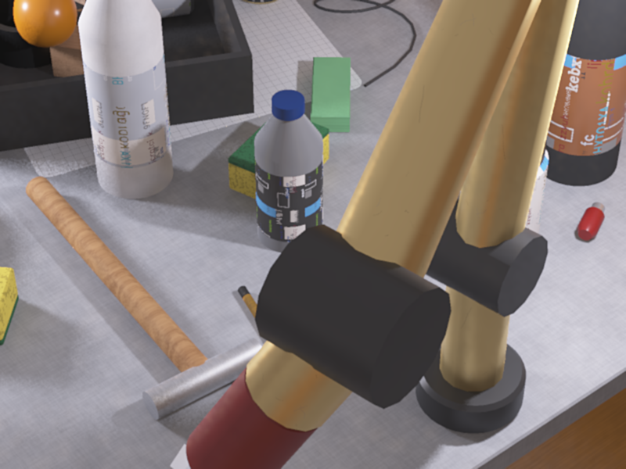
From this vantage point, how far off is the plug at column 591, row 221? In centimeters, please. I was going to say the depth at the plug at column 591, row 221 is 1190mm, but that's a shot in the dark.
150 cm
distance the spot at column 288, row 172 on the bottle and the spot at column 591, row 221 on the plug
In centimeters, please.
30 cm
